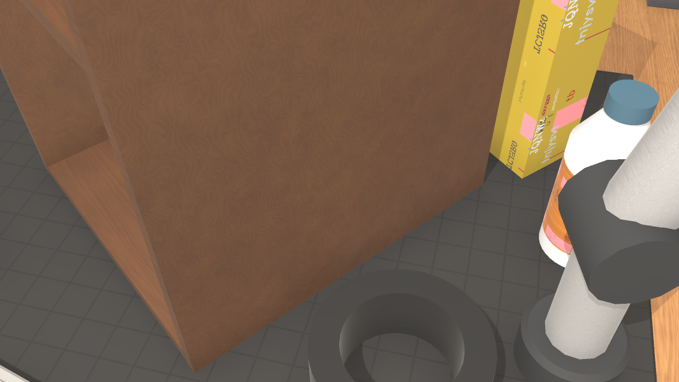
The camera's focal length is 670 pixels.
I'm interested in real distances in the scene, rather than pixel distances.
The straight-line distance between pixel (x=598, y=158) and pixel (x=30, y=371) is 15.8 inches.
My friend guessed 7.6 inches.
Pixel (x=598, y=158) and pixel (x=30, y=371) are 15.8 inches apart.
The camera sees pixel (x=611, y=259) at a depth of 12.8 inches.
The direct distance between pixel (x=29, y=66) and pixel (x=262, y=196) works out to 9.9 inches.
